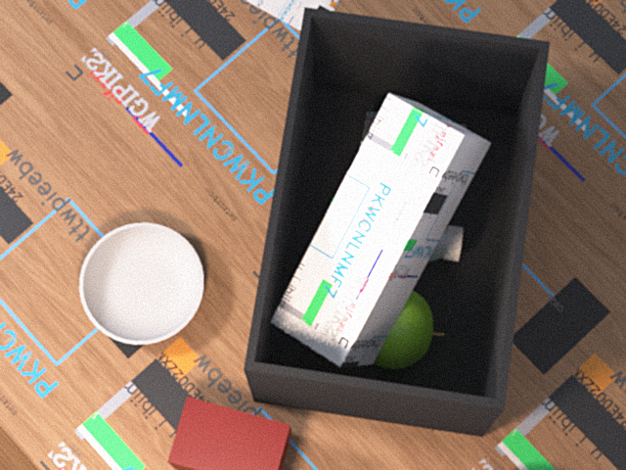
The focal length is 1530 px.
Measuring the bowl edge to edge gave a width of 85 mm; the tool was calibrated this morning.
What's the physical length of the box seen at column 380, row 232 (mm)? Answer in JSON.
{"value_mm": 167}

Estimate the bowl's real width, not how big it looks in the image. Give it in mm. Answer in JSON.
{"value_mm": 85}

